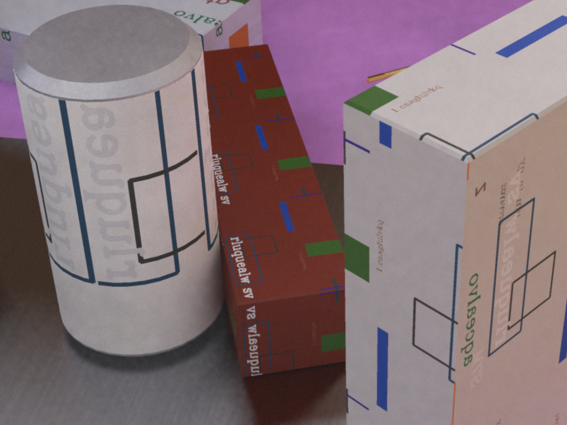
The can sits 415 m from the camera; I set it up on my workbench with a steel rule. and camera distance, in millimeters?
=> 415 m can't be right. It looks like about 415 mm.
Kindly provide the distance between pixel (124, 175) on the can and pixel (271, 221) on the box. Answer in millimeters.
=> approximately 80 mm
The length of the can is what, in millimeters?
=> approximately 133 mm
